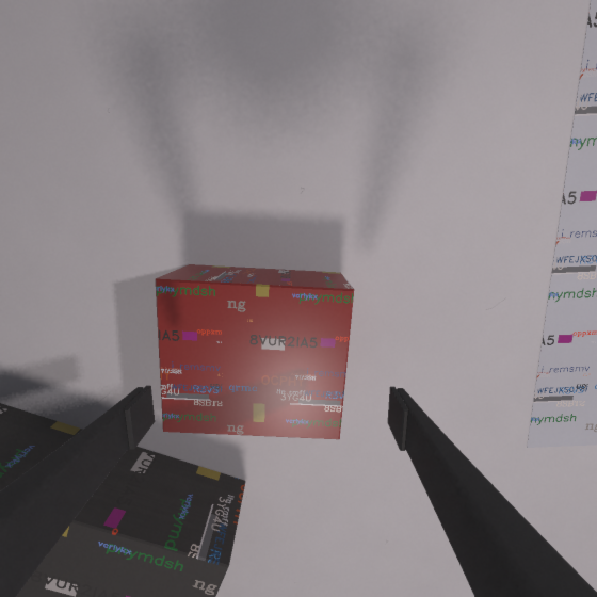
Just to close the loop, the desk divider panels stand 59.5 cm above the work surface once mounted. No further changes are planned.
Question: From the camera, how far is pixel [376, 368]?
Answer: 20.1 cm

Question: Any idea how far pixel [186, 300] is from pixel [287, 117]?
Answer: 10.7 cm

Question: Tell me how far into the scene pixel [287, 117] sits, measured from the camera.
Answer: 16.7 cm

